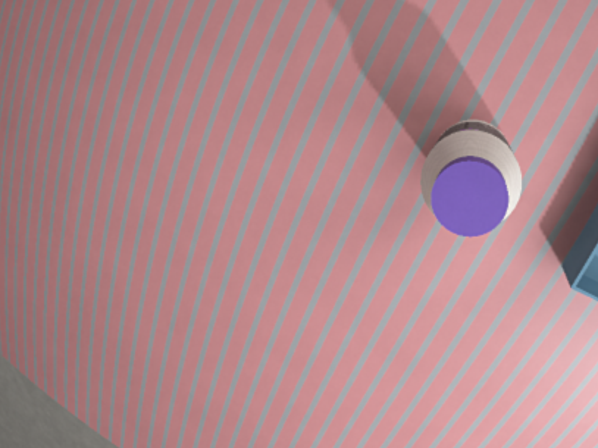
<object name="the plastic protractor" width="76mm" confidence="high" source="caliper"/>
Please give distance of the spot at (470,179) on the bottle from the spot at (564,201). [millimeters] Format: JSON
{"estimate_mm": 121}

